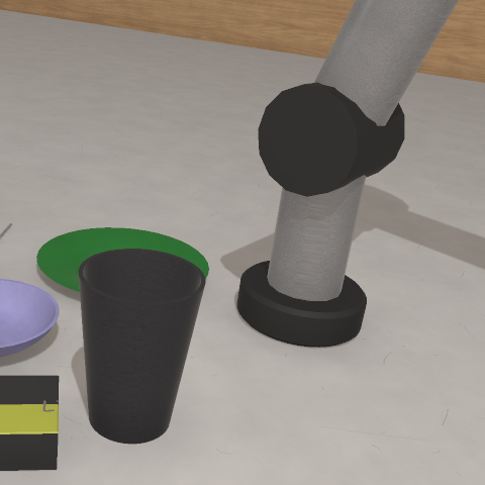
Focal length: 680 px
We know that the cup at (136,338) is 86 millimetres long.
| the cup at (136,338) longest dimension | 86 millimetres |
